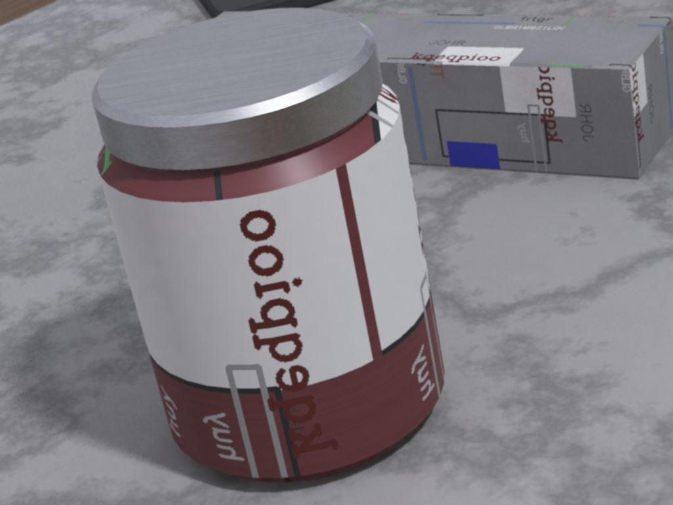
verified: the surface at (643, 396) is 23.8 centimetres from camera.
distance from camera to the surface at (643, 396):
23.8 centimetres
